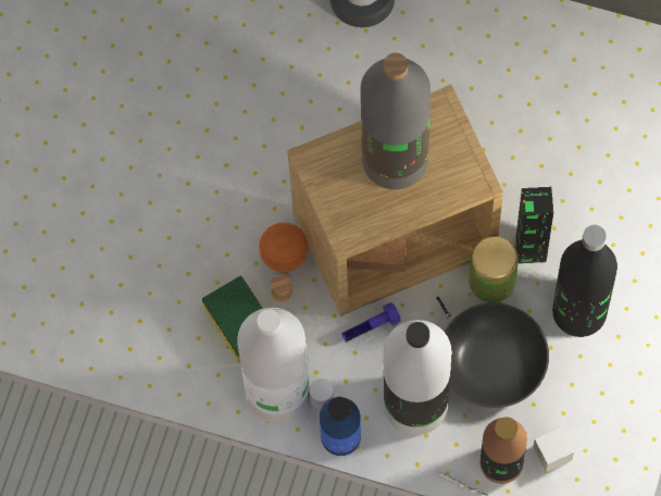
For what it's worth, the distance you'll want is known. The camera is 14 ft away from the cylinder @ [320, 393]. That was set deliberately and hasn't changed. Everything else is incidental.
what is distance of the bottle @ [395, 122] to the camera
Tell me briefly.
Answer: That's 12.8 ft.
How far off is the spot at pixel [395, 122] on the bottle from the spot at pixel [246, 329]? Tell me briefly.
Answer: Straight line: 1.3 ft.
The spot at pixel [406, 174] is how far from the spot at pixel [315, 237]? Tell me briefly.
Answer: Straight line: 0.7 ft.
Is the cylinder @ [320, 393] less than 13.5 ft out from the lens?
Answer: No.
